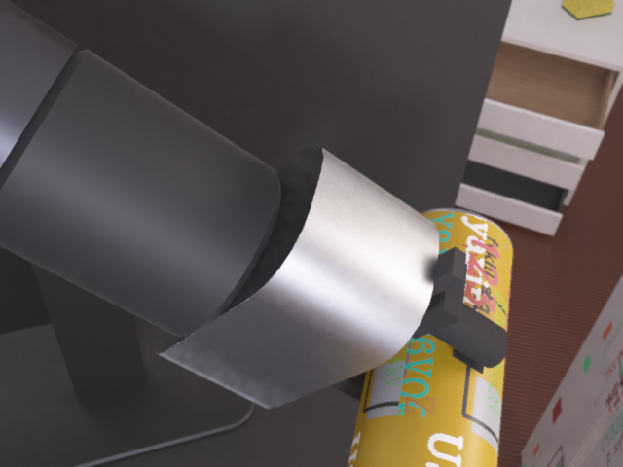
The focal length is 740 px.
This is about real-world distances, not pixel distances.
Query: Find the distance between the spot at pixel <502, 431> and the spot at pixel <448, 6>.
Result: approx 46.4 in
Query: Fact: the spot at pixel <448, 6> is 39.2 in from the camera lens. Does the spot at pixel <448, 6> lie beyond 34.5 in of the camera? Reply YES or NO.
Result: YES.
